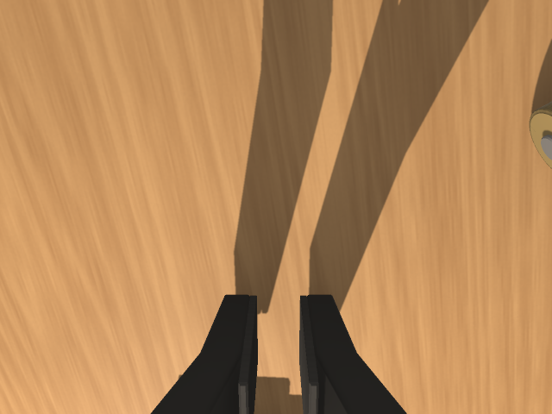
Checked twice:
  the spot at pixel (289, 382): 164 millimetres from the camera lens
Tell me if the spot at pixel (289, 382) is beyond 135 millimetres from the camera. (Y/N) Y
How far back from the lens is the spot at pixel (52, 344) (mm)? About 161 millimetres
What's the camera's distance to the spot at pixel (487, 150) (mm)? About 136 millimetres
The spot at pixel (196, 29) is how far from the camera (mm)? About 127 millimetres
